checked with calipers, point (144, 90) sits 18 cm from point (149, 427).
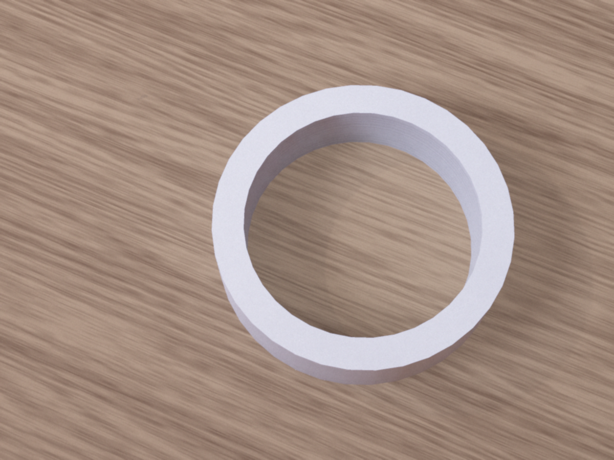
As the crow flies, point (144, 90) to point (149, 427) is 18 cm.
